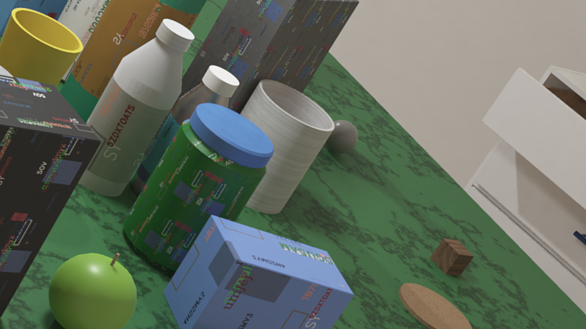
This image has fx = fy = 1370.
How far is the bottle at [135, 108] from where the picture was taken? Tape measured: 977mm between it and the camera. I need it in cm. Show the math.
Depth = 97.7 cm, as given
There's nothing to calculate: the depth is 97.7 cm.
